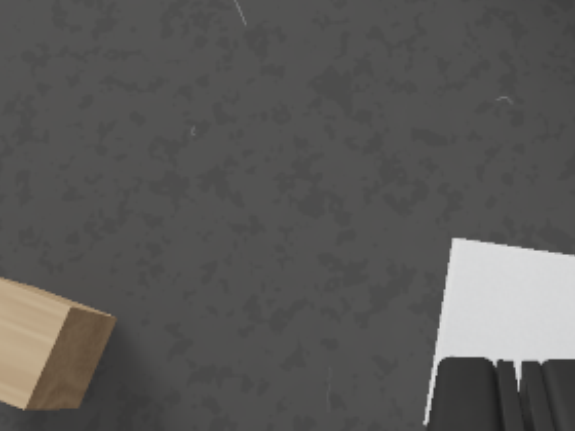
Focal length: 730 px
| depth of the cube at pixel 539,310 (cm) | 12 |
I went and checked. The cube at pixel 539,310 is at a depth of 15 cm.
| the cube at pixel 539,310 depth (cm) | 15 |
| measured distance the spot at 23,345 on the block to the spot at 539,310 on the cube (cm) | 12 |
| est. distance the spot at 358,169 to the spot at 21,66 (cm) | 11 |
